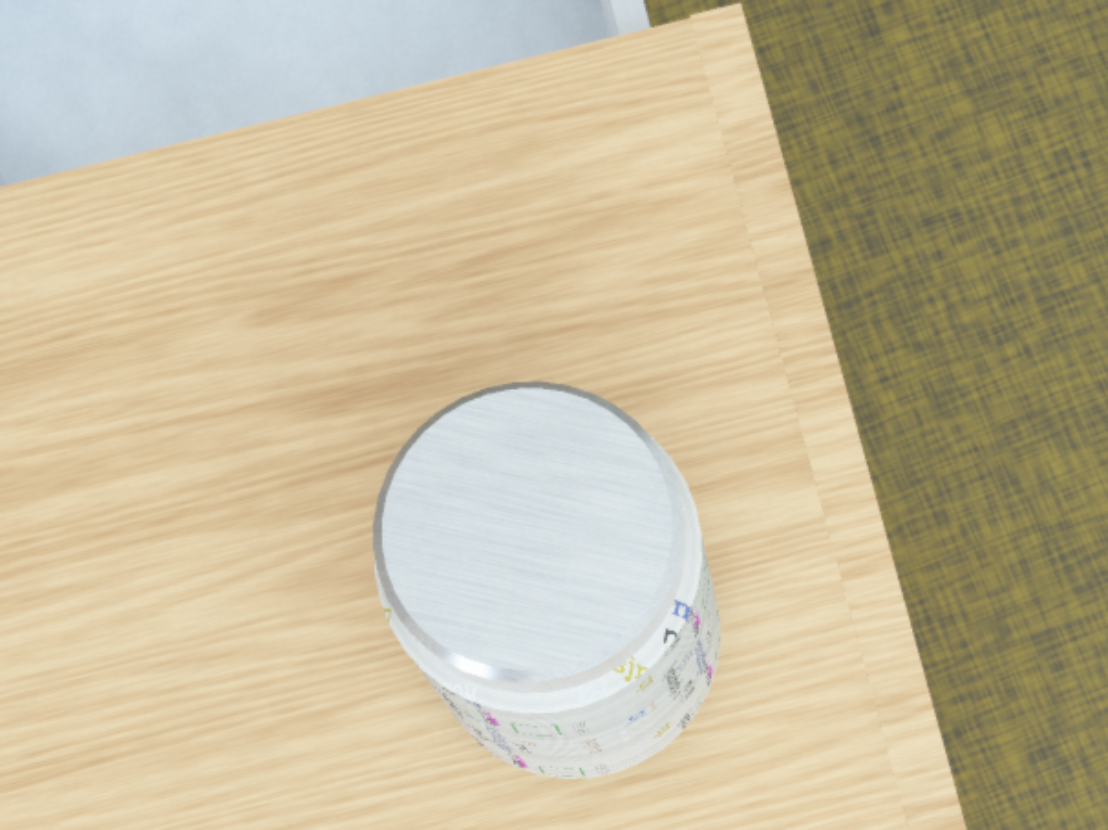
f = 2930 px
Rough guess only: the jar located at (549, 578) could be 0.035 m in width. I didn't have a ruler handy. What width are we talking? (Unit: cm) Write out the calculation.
Depth ≈ 56.6 cm
Endpoints: (385, 616), (703, 547)
Apparent size = sqrt((703 - 385)^2 + (616 - 547)^2) = 325 px
Physical size = depth * apparent size / focal length = 56.6 * 325 / 2930 = 6.3 cm
